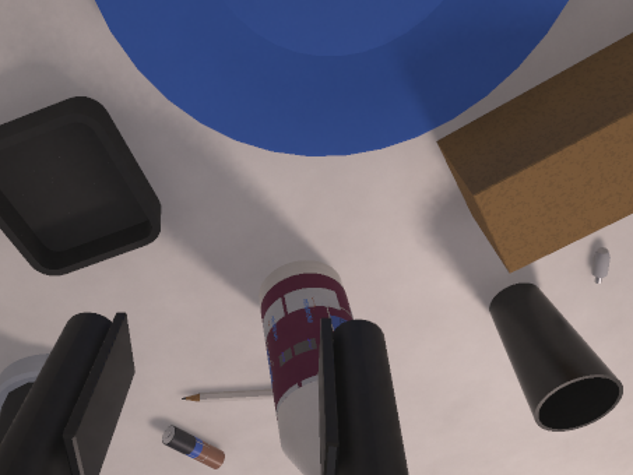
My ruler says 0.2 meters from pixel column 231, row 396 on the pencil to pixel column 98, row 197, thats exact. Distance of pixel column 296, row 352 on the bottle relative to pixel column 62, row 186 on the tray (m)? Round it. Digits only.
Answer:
0.16
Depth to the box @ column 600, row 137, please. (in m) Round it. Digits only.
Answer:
0.31
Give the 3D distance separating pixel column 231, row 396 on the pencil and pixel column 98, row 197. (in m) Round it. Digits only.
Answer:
0.2
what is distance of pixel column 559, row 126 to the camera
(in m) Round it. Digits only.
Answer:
0.32
